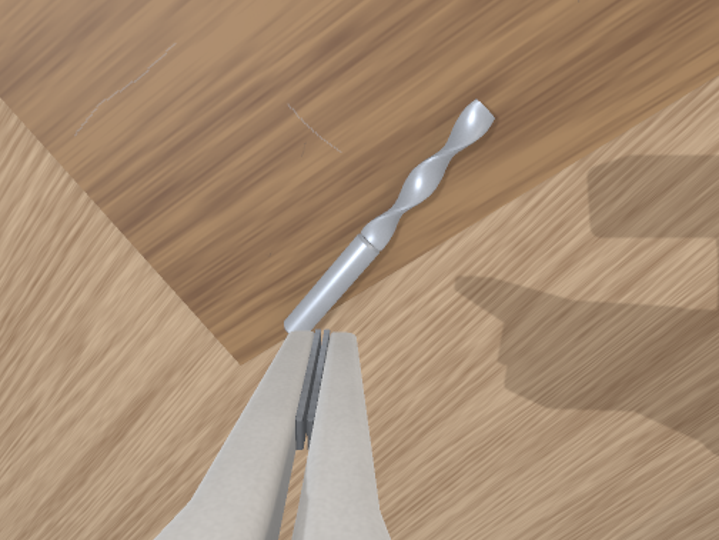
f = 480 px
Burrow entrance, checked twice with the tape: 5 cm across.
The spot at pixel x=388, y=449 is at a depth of 25.8 cm.
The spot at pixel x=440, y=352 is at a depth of 23.5 cm.
